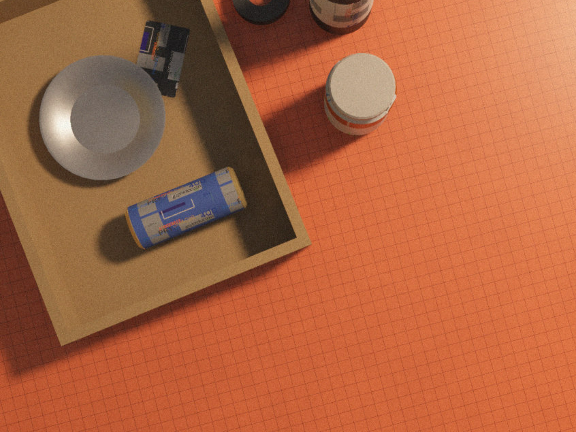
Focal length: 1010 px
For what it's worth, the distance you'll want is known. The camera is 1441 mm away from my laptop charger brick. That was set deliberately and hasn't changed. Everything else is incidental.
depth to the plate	1208 mm
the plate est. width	147 mm
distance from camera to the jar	1090 mm
